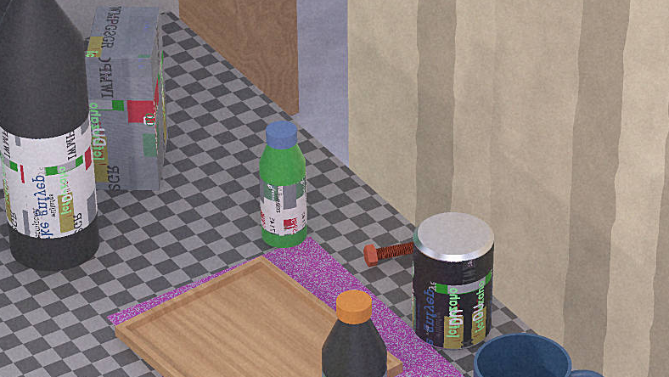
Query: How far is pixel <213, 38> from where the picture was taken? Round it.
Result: Approx. 3.6 metres.
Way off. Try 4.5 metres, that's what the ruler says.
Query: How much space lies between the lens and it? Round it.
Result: 4.5 metres.
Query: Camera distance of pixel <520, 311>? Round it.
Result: Approx. 3.5 metres.
